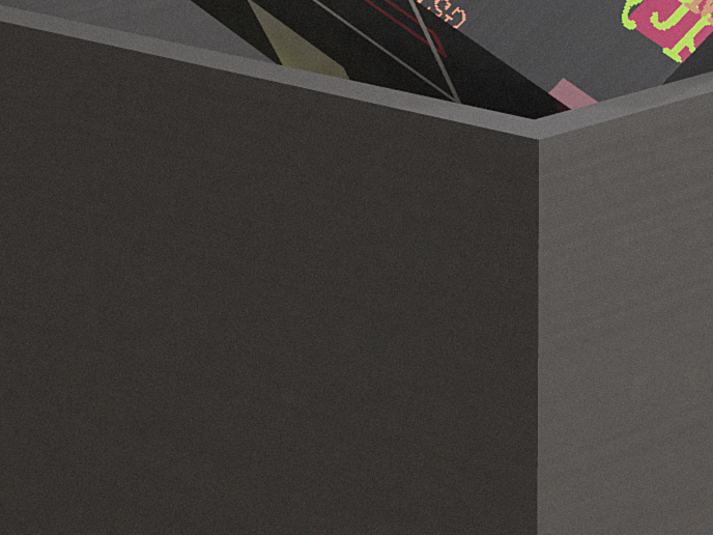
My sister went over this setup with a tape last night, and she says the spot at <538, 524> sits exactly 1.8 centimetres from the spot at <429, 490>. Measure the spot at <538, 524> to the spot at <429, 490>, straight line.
1.8 centimetres
